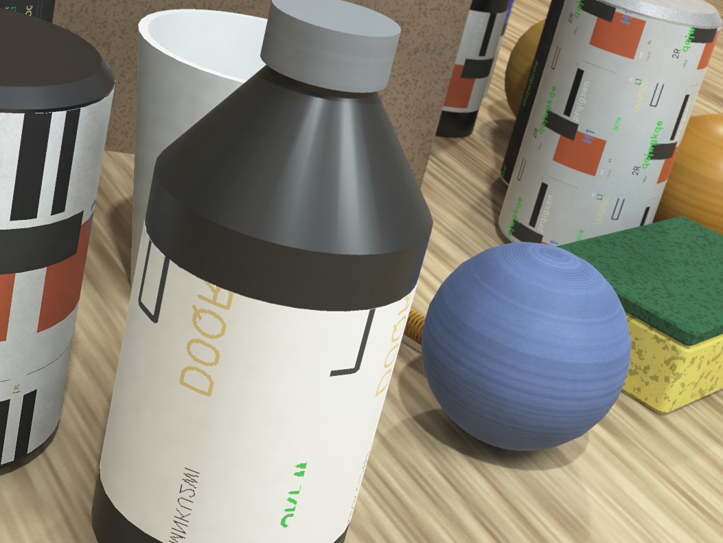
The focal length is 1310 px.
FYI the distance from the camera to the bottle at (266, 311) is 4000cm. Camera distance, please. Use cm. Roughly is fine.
I think there's been a mix-up: it looks like 29cm, not 4000cm.

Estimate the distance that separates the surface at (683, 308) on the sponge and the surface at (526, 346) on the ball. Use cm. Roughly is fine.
approximately 11cm

